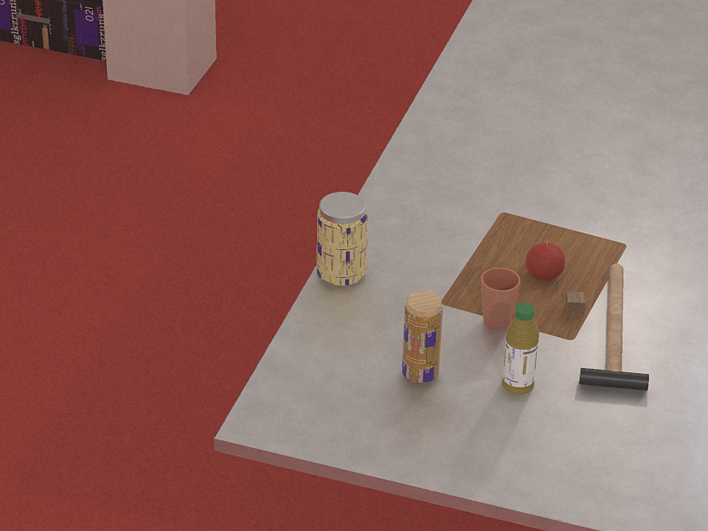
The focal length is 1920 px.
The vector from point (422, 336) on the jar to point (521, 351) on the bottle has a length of 0.16 m.
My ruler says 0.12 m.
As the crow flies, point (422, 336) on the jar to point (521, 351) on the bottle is 0.12 m.
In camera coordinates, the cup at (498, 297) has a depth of 2.41 m.
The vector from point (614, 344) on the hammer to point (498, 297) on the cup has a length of 0.16 m.
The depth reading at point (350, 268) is 2.5 m.
